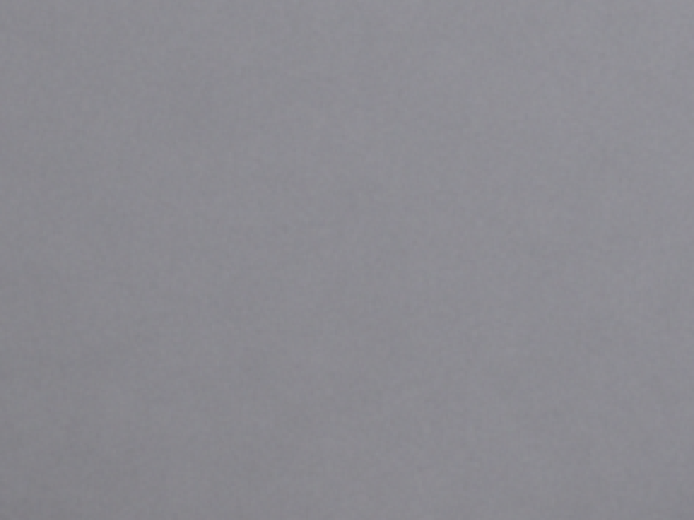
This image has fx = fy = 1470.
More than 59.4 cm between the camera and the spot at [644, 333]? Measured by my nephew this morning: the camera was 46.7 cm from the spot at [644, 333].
no
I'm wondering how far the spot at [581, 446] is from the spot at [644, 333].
5.9 cm
